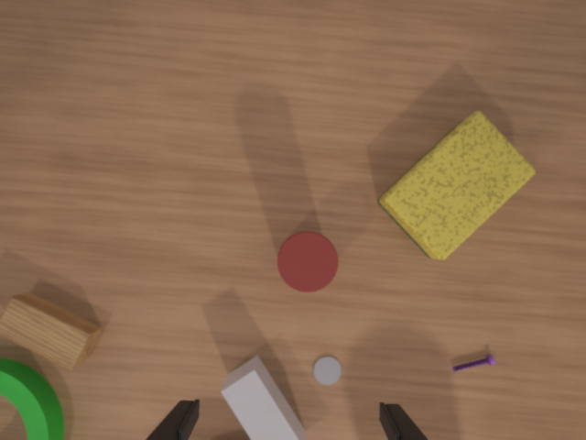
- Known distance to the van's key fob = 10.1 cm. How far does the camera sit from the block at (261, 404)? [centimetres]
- The camera sees the block at (261, 404) at a depth of 32 cm.
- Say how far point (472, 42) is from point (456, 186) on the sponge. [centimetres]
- Point (456, 186) on the sponge and point (472, 42) are 12.2 cm apart.
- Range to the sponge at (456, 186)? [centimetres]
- The z-distance from the camera to the sponge at (456, 186) is 33.8 cm.
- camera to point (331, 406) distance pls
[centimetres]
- The distance from the camera to point (331, 406) is 36 cm.
